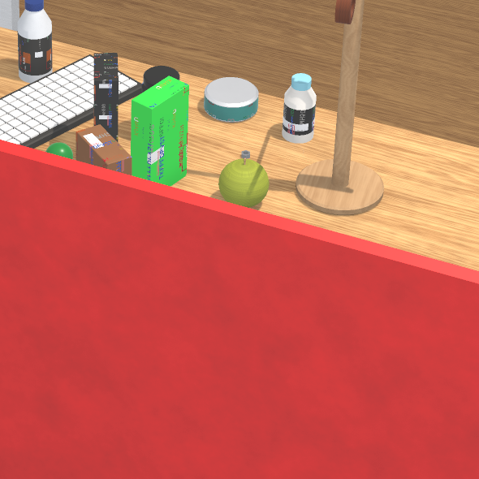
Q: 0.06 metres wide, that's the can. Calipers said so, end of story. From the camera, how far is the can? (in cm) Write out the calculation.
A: Actual span ≈ 6.0 cm (as stated)
Endpoints: (204, 99), (257, 99)
Apparent span = 257 - 204 = 53 px
Focal length ≈ 2020 px
Depth = focal length × actual span / apparent span = 2020 × 6.0 / 53 = 228.7 cm
